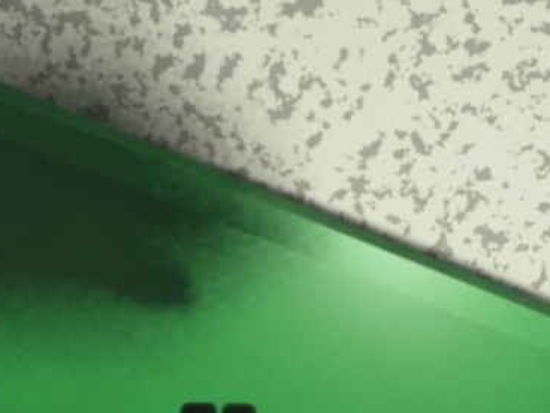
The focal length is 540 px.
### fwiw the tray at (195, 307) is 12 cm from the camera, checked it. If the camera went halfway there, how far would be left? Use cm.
6

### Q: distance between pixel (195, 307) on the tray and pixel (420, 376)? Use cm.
6

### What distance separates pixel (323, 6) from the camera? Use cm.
11

